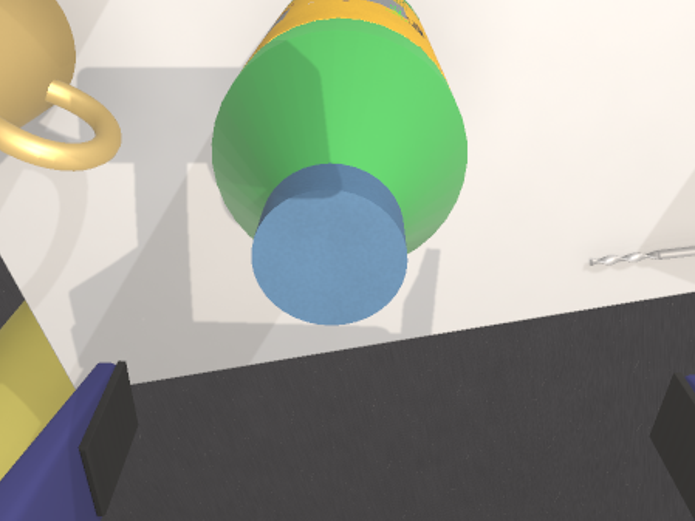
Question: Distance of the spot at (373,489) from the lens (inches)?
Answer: 52.4 inches

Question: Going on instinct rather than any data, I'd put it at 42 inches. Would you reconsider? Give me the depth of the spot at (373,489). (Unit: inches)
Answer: 52.4 inches

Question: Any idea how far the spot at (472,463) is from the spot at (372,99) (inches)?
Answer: 49.2 inches

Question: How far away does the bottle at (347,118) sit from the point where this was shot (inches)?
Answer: 5.4 inches

